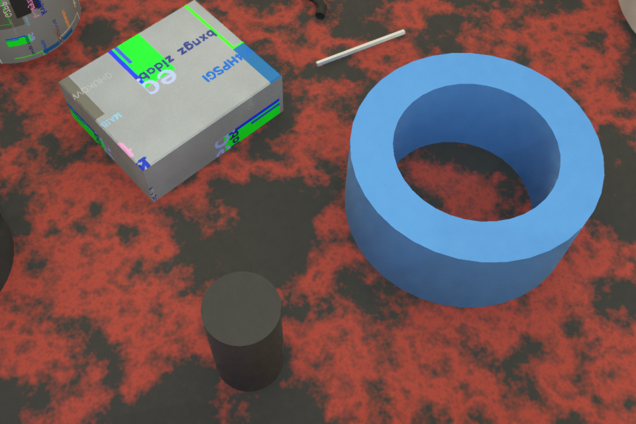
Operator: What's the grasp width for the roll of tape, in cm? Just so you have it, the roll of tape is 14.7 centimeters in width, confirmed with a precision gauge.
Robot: 14.7 centimeters
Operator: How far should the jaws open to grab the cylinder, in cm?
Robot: roughly 3.9 centimeters
